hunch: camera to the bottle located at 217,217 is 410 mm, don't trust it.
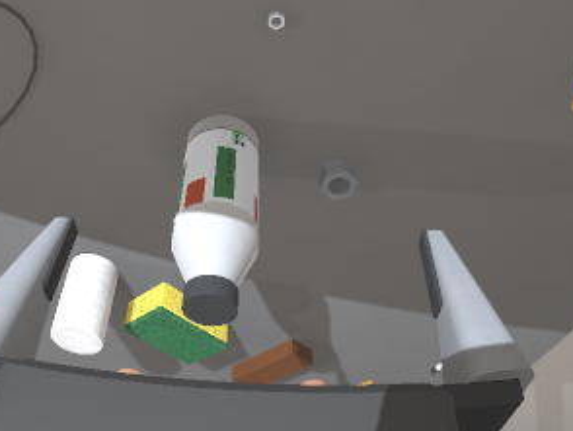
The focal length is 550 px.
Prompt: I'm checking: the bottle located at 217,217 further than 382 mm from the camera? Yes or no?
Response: No

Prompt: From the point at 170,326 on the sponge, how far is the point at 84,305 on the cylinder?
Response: 89 mm

